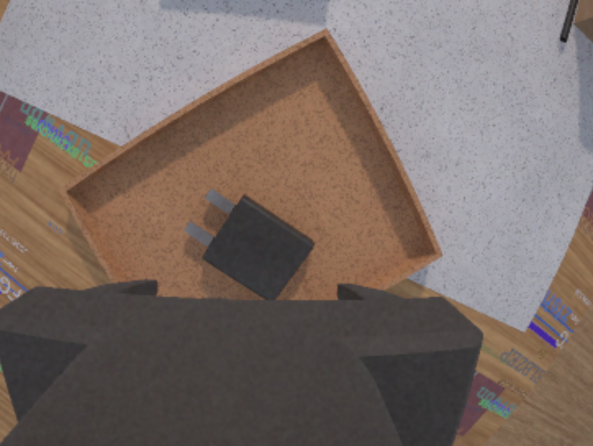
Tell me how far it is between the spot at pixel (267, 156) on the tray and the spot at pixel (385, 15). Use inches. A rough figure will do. 4 inches
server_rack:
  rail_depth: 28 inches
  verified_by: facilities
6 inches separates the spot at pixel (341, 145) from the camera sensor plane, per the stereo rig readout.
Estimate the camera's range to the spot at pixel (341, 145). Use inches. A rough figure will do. 6 inches
